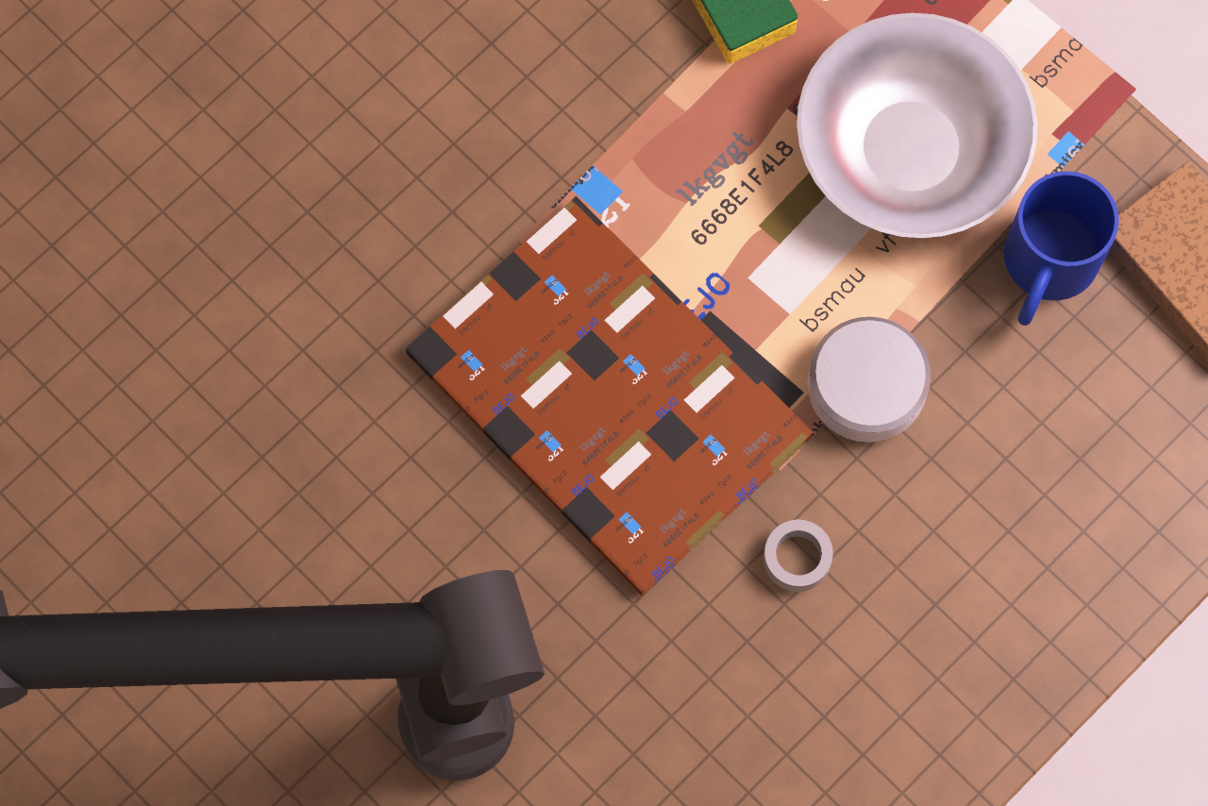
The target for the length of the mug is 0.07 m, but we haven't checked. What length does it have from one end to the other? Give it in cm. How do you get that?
Distance from the camera ≈ 202.7 cm
Opposite edges: (1018, 318), (1089, 177)
Size in the image = √((1089 − 1018)² + (318 − 177)²) = 158 px
Focal length ≈ 2890 px
Actual size = distance from the camera × size in the image ÷ focal length = 202.7 × 158 ÷ 2890 = 11.1 cm
